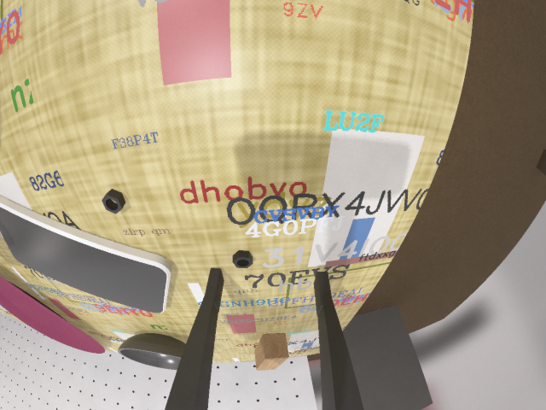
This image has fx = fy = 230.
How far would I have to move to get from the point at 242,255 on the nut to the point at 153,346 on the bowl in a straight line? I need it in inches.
About 6 inches
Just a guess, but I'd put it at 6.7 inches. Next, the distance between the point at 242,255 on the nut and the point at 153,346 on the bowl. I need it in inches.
About 6 inches
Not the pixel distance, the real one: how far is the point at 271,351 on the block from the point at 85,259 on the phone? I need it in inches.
About 7.2 inches
